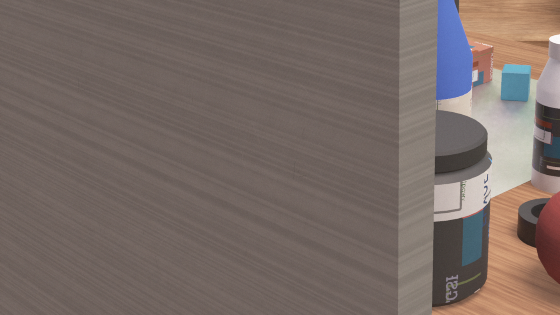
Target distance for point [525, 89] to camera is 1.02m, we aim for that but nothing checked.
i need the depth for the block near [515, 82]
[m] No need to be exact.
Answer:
1.05m
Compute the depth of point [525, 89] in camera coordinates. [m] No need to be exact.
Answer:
1.05m
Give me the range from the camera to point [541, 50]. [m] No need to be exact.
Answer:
1.21m
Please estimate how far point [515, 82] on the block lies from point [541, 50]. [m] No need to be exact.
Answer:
0.18m
